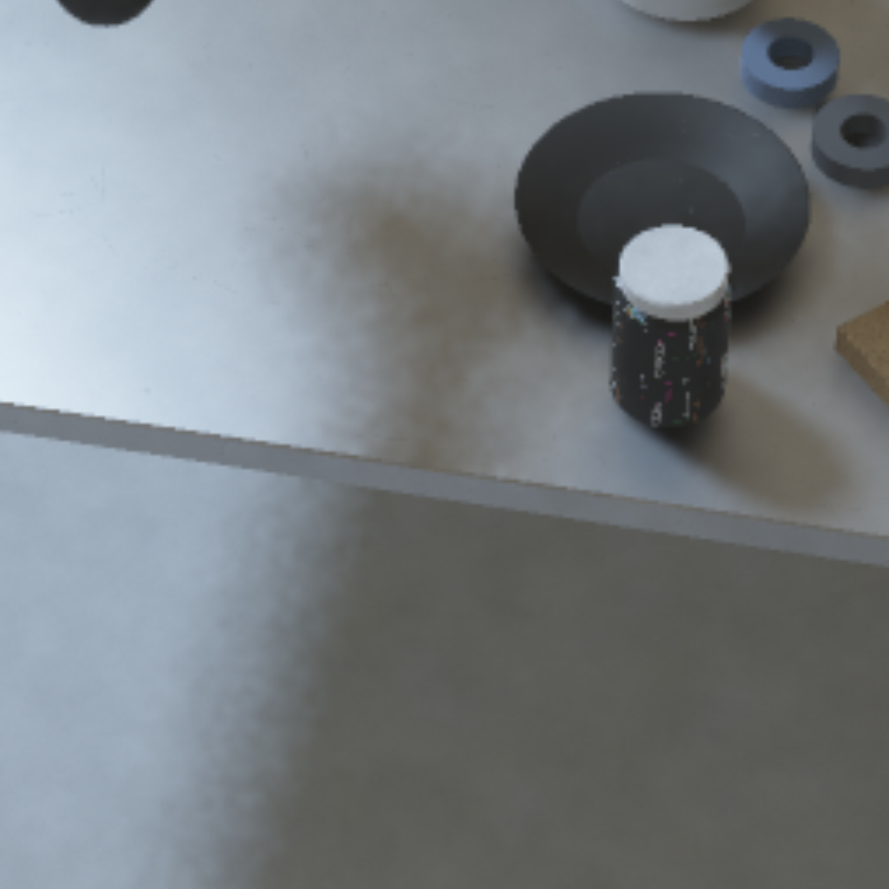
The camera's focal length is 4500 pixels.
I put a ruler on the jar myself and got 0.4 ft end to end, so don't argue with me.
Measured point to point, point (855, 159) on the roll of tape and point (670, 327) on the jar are 0.8 ft apart.
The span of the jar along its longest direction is 0.4 ft.
